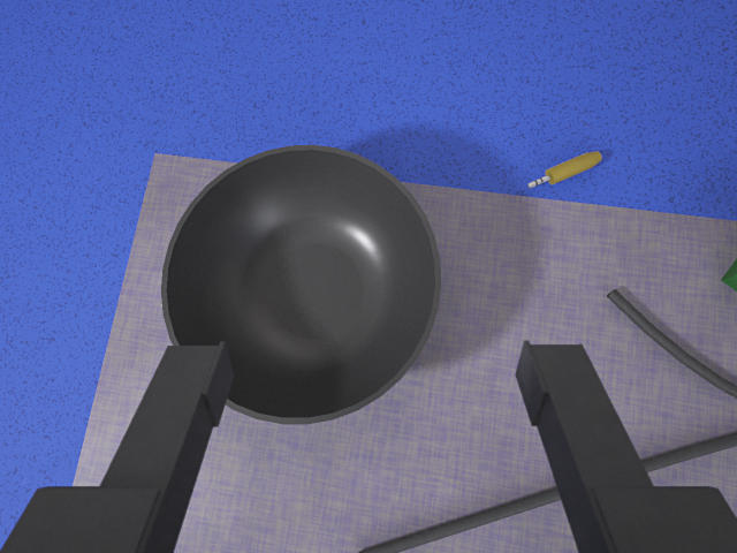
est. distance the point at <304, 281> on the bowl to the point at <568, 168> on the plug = 171mm
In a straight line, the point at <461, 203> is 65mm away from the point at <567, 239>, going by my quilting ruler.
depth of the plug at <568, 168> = 274mm
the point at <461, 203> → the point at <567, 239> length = 65mm
